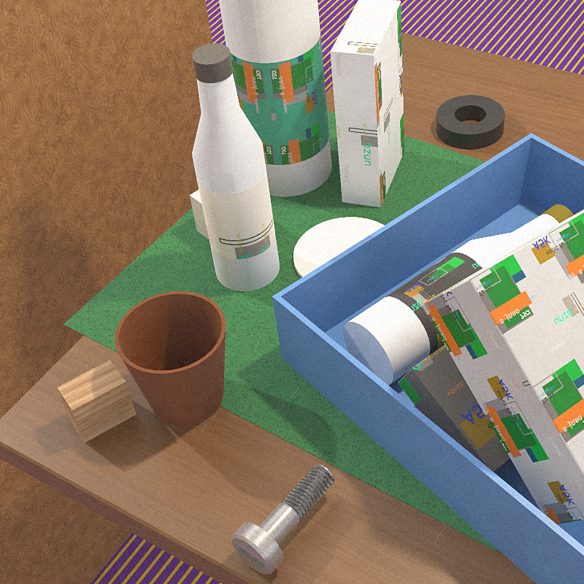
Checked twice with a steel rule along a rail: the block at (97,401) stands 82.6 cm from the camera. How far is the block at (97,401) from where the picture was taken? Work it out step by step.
Distance from the camera = 82.6 cm (your figure)
So the depth is 82.6 cm.
